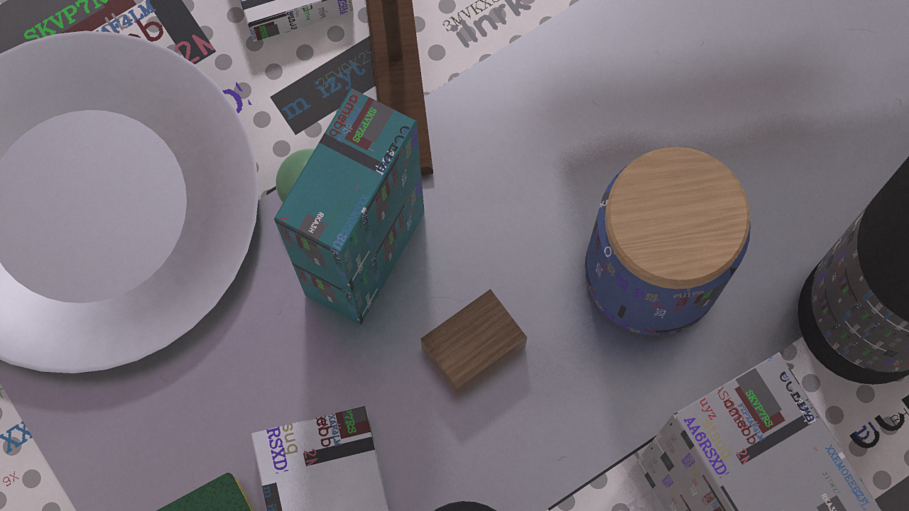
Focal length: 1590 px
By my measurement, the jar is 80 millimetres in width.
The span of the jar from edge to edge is 80 millimetres.
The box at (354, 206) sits 795 millimetres from the camera.
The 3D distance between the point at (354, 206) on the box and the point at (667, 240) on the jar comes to 167 millimetres.
